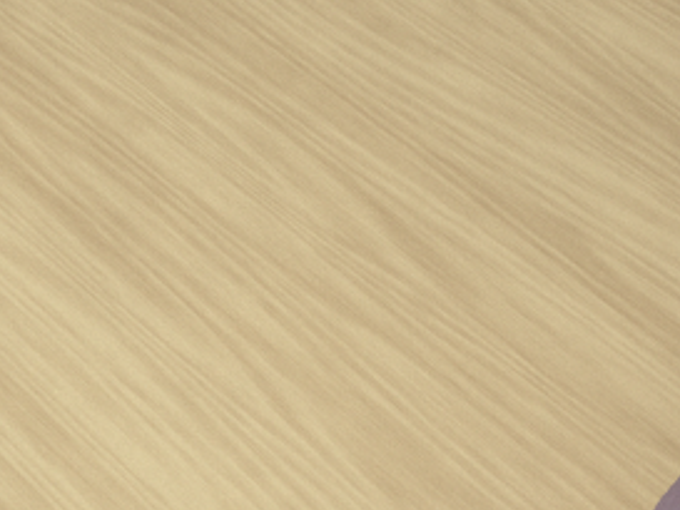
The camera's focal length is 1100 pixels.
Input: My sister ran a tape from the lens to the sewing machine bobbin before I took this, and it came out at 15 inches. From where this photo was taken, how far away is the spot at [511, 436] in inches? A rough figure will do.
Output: 10 inches
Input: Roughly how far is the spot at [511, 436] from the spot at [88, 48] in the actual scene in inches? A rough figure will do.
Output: 6 inches
